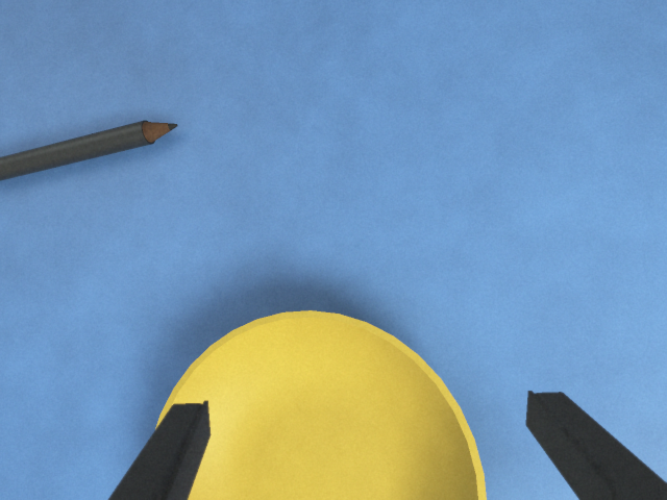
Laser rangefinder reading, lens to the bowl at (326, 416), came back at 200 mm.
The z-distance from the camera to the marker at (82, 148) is 247 mm.
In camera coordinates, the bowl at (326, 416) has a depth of 200 mm.
